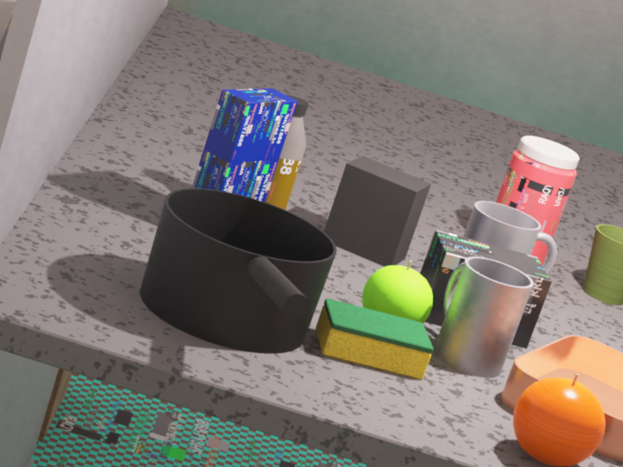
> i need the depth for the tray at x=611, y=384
2.04 metres.
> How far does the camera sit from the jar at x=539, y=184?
2.32 metres.
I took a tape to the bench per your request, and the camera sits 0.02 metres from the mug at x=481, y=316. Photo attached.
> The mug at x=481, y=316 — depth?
I think there's been a mix-up: it looks like 1.94 metres, not 0.02 metres.
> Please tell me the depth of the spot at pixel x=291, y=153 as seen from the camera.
2.14 metres.
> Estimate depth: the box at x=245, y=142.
2.05 metres.
